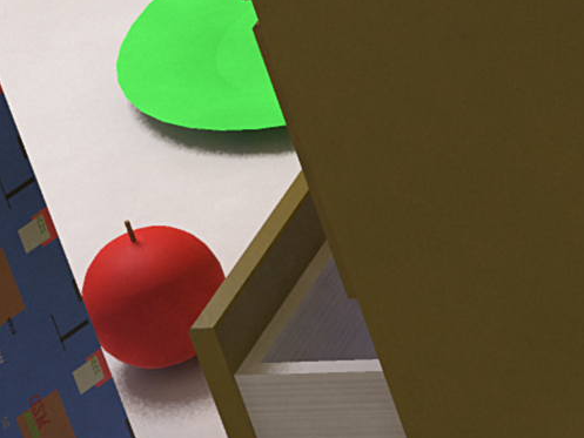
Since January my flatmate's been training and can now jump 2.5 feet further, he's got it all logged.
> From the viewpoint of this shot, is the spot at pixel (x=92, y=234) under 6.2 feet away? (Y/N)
N.
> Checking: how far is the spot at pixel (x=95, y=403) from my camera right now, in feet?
7.8 feet.
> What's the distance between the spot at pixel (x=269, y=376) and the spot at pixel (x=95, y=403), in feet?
0.5 feet.
